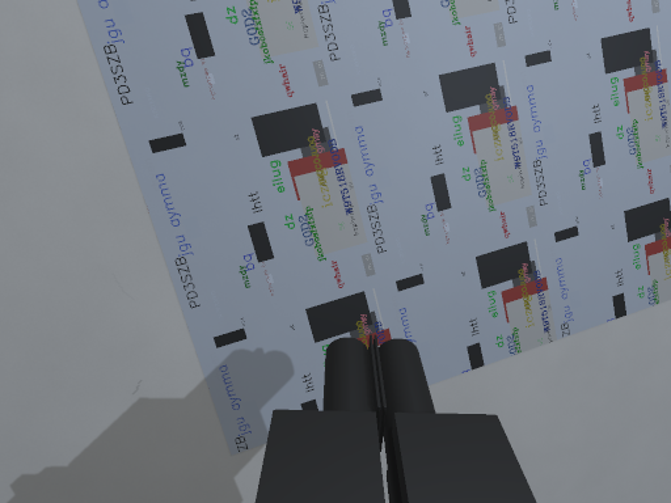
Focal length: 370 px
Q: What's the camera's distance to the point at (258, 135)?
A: 15.6 centimetres
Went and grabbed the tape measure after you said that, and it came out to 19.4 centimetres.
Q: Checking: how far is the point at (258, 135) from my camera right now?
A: 19.4 centimetres
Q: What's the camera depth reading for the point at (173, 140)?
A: 18.7 centimetres
